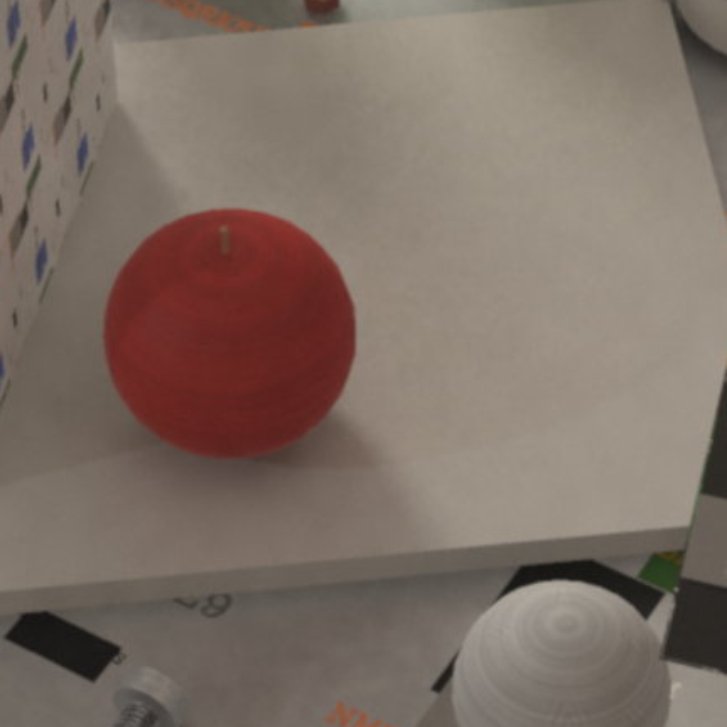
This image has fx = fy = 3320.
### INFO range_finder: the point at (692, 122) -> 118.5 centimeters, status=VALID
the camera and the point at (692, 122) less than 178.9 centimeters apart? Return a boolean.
True

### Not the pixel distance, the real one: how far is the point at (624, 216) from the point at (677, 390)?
Approximately 8.2 centimeters.

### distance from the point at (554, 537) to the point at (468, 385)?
Approximately 7 centimeters.

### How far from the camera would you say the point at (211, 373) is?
Approximately 102.8 centimeters.

